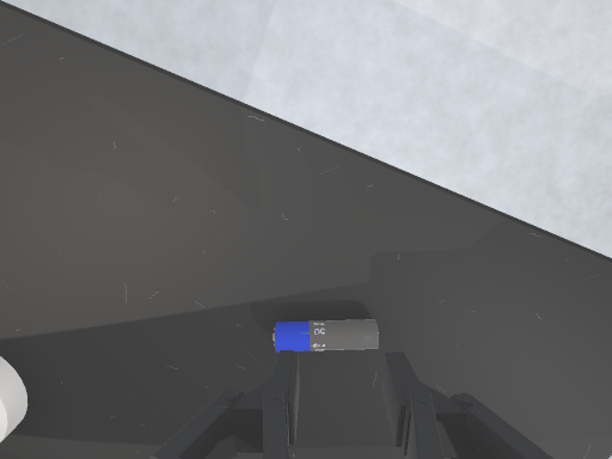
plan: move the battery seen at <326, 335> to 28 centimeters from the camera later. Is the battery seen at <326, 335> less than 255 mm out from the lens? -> yep
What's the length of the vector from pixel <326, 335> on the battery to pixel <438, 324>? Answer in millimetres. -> roughly 77 mm
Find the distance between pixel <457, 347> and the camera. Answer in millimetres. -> roughly 225 mm
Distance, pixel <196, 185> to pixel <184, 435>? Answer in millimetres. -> roughly 131 mm
